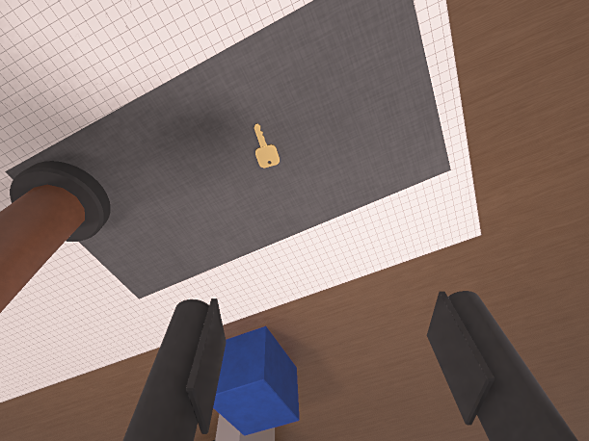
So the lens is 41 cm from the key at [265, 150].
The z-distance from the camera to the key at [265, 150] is 41 cm.
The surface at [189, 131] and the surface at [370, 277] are 173.1 cm apart.
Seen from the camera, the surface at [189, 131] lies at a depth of 39.7 cm.
